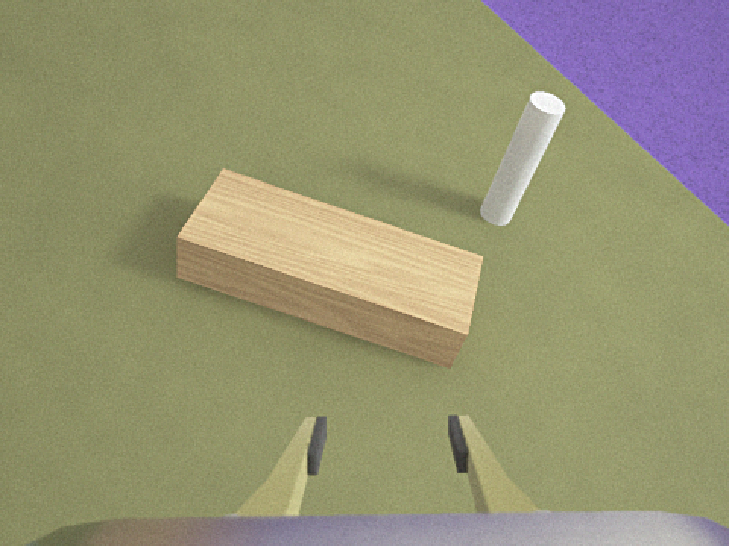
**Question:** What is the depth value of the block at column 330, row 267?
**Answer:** 0.351 m

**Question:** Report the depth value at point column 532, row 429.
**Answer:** 0.346 m

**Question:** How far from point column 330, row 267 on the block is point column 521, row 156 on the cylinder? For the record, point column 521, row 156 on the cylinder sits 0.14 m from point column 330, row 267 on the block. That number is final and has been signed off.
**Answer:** 0.14 m

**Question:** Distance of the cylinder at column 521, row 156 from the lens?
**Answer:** 0.404 m

